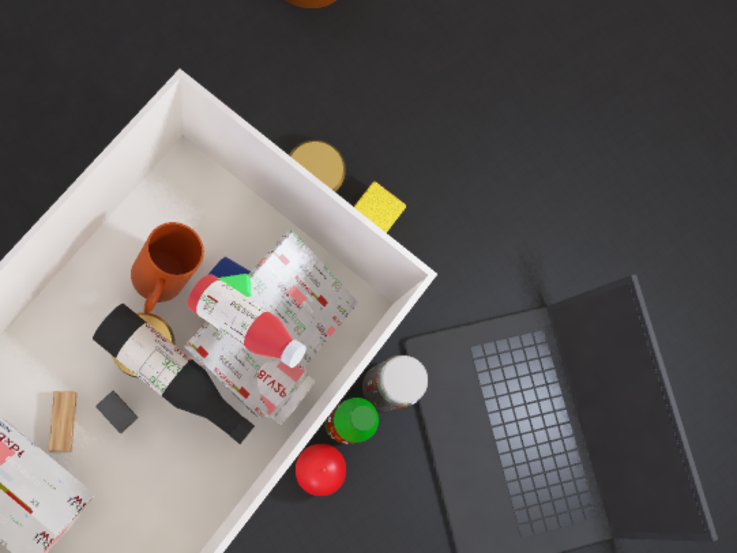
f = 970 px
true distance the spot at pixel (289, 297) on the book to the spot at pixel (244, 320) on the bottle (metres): 0.13
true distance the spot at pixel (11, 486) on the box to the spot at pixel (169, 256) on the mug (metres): 0.36
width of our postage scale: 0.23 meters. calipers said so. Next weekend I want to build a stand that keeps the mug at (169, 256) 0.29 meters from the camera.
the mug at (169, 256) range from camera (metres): 1.34
